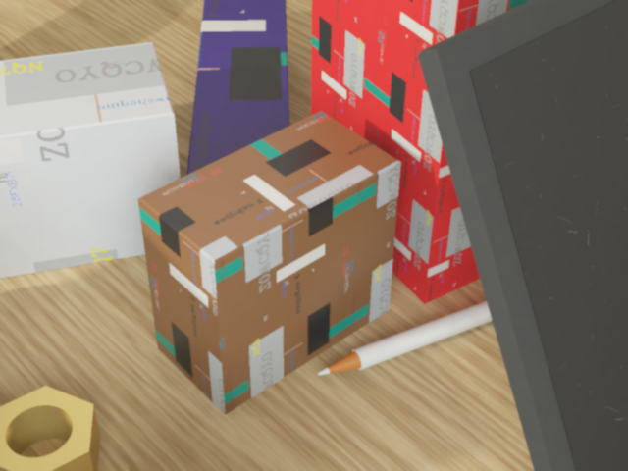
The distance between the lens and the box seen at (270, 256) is 0.374 meters.
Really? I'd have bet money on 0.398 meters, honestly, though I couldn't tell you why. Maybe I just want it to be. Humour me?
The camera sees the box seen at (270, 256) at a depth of 0.374 meters.
